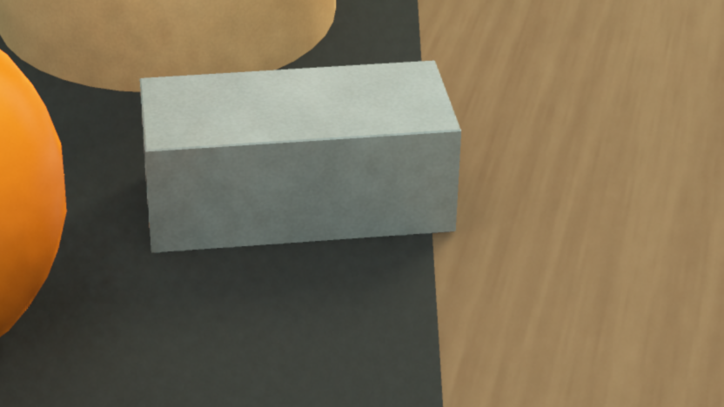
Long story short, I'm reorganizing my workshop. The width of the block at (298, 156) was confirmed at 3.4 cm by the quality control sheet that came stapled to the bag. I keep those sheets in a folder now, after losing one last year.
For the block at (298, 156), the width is 3.4 cm.
